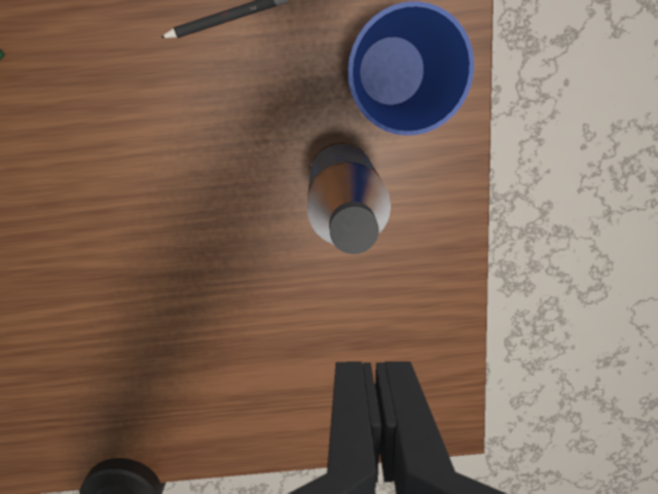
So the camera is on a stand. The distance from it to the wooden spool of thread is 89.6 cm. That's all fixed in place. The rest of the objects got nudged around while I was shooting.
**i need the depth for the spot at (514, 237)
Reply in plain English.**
The range from the camera to the spot at (514, 237) is 115.4 cm.

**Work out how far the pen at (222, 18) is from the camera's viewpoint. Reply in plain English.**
The distance from the camera to the pen at (222, 18) is 40.5 cm.

